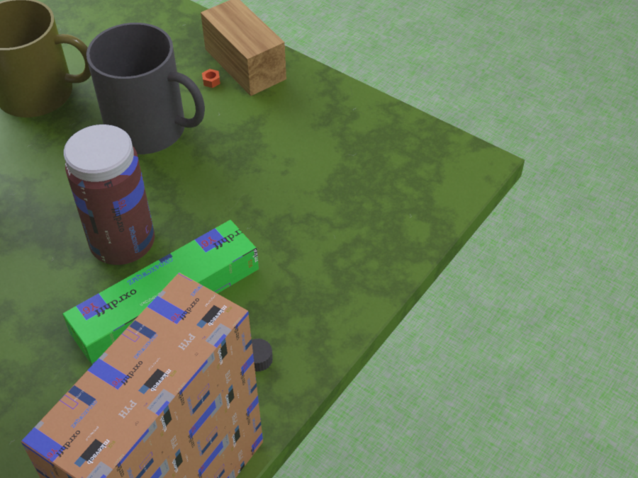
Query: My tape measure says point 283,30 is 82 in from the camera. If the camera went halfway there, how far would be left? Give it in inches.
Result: 41 in
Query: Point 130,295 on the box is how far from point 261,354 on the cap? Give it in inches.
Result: approximately 4.7 in
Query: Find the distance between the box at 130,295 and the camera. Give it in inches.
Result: approximately 31.4 in
